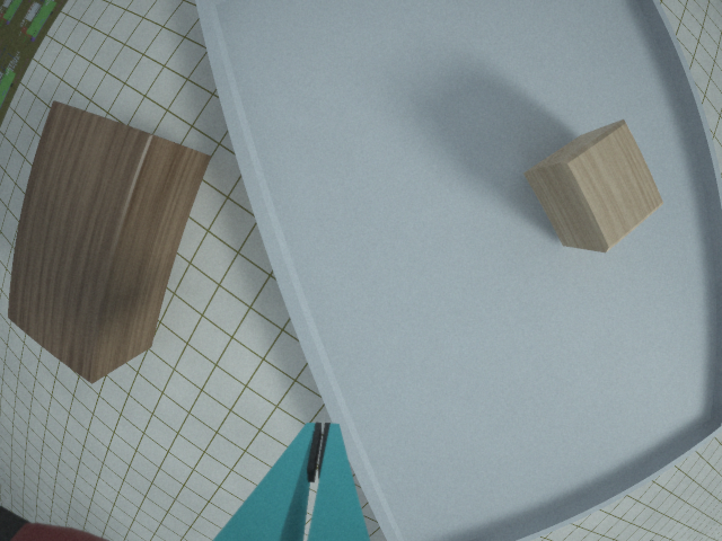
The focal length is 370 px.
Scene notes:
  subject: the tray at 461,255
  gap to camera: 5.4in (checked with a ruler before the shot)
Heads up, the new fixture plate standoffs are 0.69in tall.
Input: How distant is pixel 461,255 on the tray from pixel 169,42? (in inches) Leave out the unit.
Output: 6.2
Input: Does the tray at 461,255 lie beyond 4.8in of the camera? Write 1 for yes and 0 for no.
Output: 1
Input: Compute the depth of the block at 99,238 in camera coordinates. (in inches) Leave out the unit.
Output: 3.8
